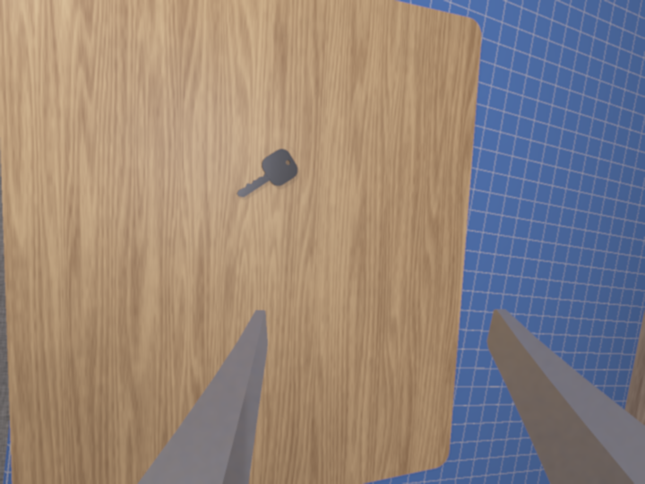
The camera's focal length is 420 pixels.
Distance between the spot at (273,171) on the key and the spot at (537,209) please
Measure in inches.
Approx. 12.1 inches.
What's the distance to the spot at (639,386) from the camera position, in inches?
Approx. 21.9 inches.
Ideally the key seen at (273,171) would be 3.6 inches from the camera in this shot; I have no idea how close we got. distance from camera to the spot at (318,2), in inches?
Approx. 14.3 inches.
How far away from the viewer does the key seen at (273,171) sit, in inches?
Approx. 14.3 inches.
